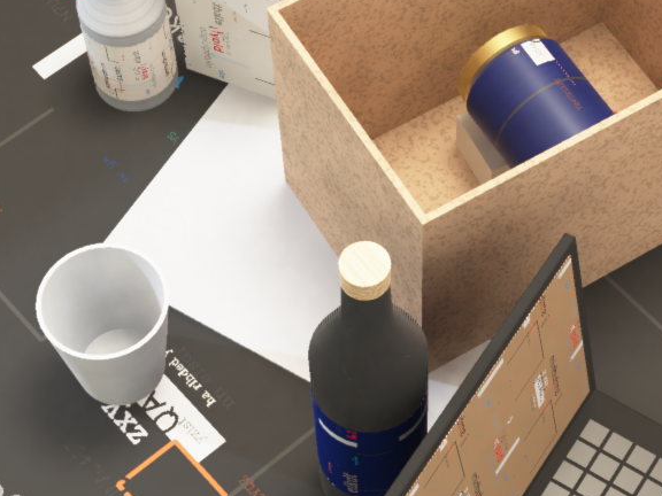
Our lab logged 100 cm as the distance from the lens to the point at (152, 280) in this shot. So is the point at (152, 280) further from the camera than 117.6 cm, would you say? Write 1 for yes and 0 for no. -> 0
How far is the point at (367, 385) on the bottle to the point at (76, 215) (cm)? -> 28.8 cm
